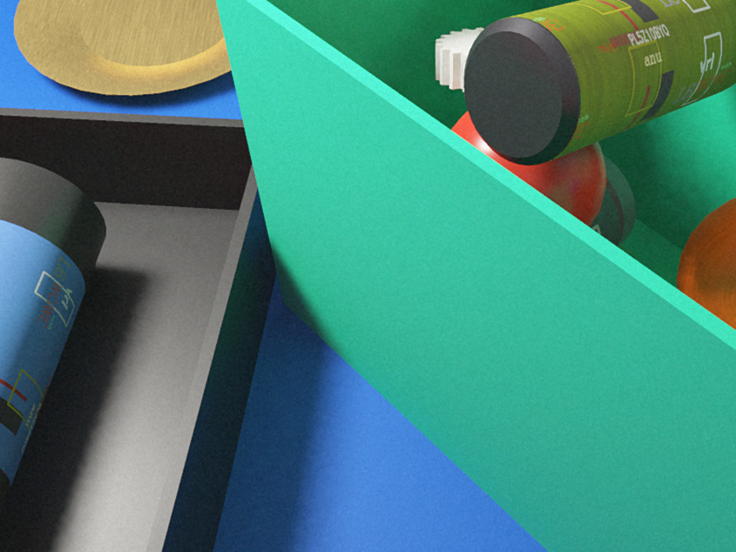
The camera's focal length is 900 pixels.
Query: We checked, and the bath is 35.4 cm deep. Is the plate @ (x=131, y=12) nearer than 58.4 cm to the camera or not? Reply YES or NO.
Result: NO
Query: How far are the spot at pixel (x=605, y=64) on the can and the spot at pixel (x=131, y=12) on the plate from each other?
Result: approximately 48.4 cm
